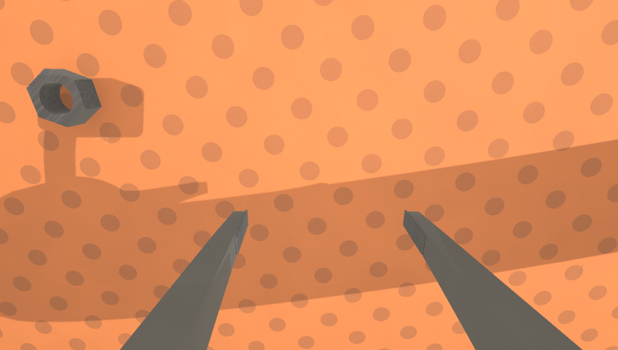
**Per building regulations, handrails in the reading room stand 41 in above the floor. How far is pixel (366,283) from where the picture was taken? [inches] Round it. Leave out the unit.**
8

